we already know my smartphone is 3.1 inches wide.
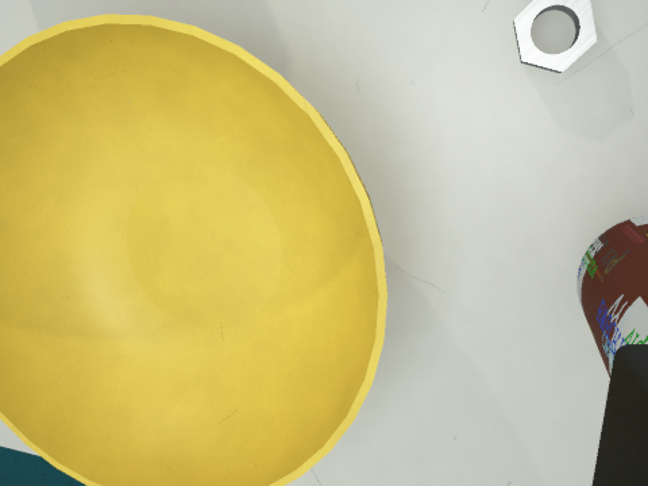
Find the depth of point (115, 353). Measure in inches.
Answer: Point (115, 353) has a depth from the camera of 11.6 inches.
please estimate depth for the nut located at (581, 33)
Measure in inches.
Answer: Relative to the camera, the nut located at (581, 33) sits at a depth of 8.4 inches.
